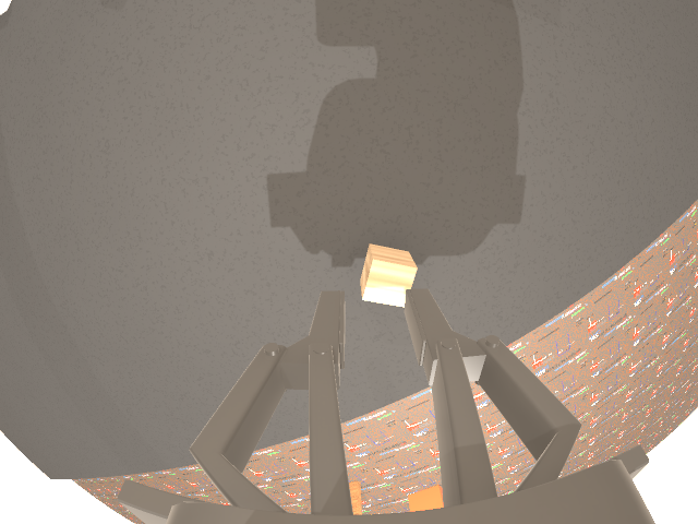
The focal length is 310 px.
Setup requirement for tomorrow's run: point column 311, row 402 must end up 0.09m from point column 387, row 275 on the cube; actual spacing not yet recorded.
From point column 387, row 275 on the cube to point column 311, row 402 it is 0.08m.
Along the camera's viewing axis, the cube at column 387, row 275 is 0.14m out.
